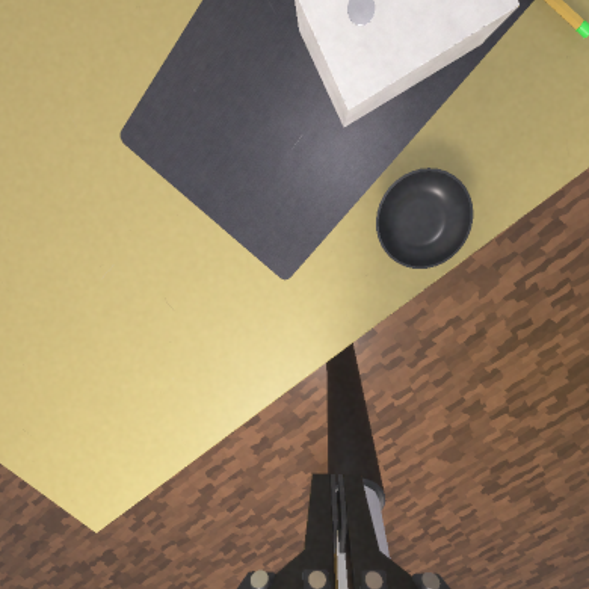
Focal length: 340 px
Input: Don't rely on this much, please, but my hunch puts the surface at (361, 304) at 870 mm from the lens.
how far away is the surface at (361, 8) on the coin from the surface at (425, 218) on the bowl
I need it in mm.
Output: 209 mm
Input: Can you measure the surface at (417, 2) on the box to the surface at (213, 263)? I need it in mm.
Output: 329 mm
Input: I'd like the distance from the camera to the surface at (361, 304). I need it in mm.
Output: 451 mm
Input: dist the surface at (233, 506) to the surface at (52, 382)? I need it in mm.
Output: 1394 mm
